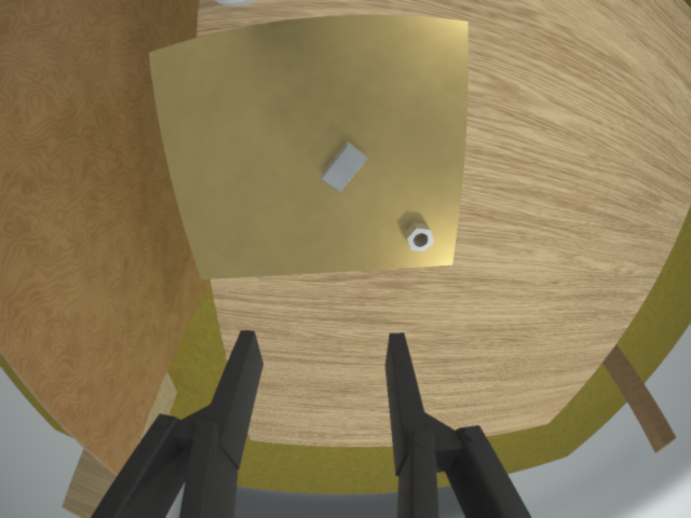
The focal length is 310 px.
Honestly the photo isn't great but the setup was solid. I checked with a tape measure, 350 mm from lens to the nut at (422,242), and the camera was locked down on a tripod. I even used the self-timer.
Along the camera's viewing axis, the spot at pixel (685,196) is 319 mm out.
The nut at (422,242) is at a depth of 350 mm.
